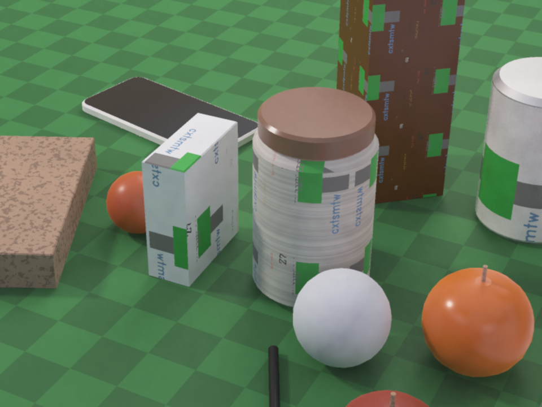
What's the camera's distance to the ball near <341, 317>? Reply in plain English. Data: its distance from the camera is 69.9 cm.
Measured from the camera, the ball near <341, 317> is 69.9 cm away.

